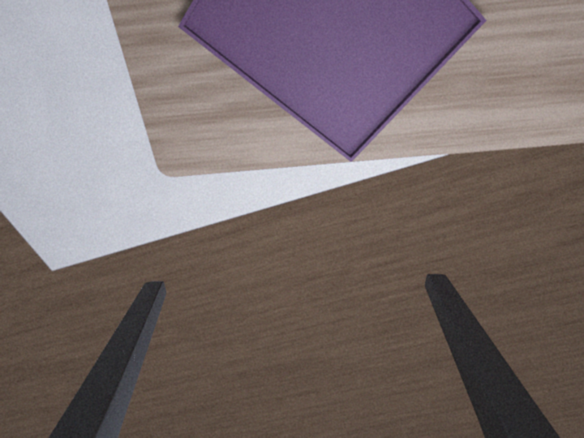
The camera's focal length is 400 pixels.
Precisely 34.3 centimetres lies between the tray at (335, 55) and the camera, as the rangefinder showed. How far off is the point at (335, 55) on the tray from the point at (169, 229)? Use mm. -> 254 mm
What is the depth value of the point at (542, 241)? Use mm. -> That's 1431 mm.
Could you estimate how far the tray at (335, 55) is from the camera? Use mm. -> It's 343 mm away.
